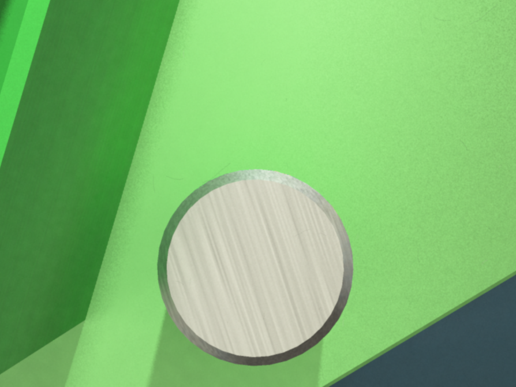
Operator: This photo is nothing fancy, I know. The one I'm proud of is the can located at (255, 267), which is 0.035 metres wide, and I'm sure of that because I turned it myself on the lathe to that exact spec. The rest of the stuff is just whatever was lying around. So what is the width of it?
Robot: 0.035 metres
